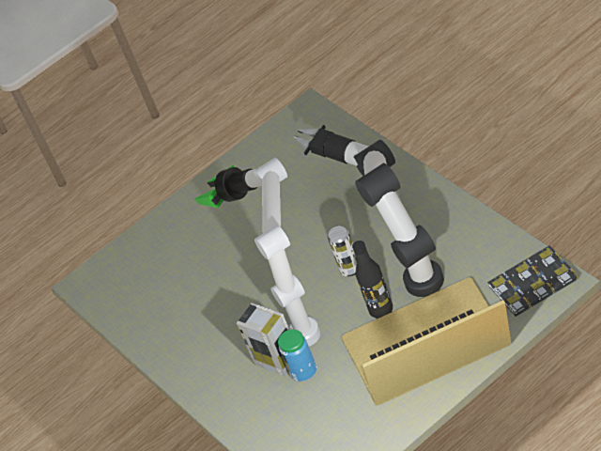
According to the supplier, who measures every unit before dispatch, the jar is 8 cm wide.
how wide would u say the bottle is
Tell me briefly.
8 cm wide.
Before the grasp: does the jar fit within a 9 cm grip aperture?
yes
